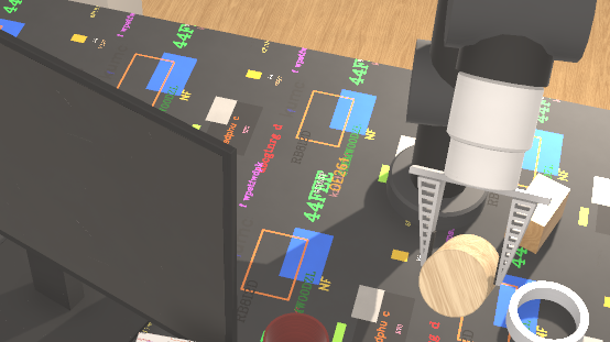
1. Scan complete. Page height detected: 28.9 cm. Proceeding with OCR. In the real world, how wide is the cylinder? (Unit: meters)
0.077
